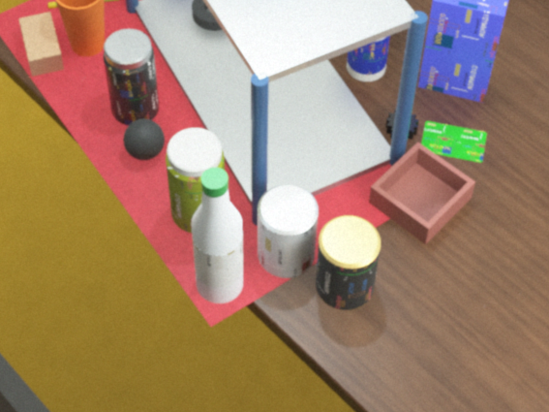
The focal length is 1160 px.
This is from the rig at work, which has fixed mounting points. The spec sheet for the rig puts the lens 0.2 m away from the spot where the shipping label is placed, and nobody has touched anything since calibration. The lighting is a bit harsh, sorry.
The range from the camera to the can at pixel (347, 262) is 1.4 m.
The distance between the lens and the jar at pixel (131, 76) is 1.5 m.
